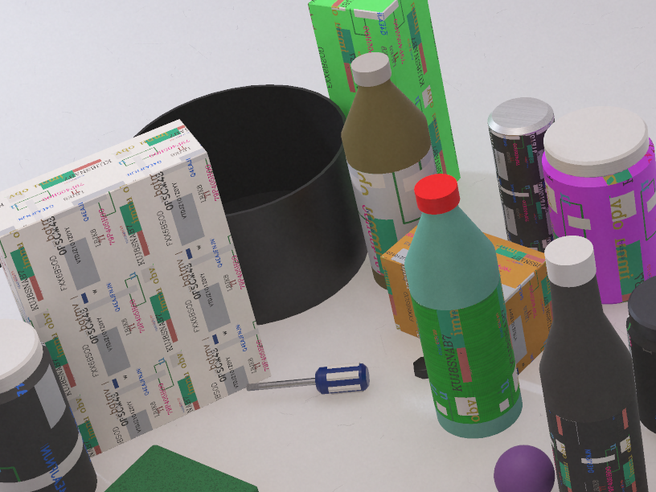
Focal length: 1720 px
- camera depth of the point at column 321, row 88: 1.72 meters
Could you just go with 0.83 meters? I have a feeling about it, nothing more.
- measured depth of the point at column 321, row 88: 1.72 meters
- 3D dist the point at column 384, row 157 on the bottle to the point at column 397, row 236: 0.08 meters
